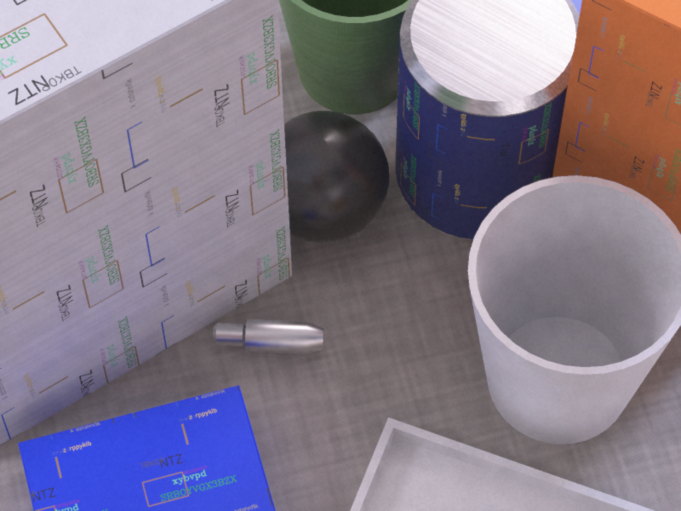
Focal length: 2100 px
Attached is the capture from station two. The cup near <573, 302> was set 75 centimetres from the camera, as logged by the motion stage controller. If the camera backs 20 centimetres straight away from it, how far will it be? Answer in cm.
95 centimetres.

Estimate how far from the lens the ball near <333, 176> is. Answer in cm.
Approximately 73.9 centimetres.

